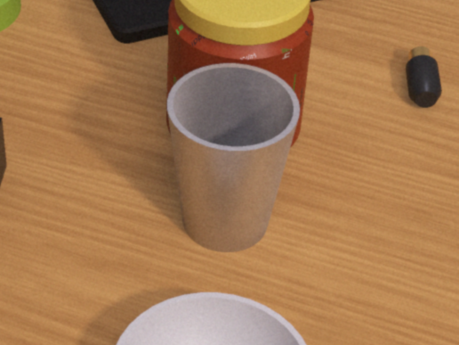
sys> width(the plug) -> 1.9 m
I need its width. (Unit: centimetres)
About 1.9 cm, going by the photo. Is 1.9 m a typo?
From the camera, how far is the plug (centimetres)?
Roughly 72.2 cm.
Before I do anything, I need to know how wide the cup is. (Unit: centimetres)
Roughly 5.8 cm.
